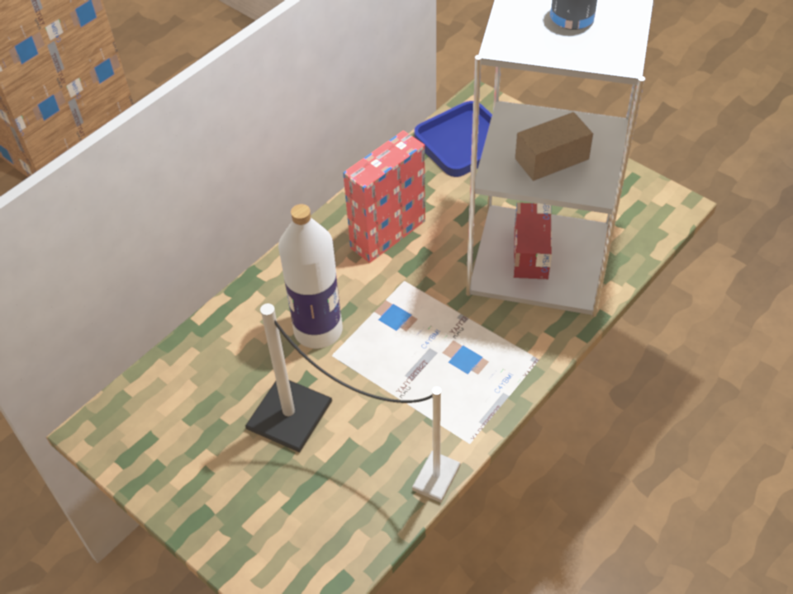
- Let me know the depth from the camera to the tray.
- That's 2.16 m.
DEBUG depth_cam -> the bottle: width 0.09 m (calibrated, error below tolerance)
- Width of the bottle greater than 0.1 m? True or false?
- false
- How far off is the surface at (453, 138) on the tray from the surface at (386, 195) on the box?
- I get 0.38 m.
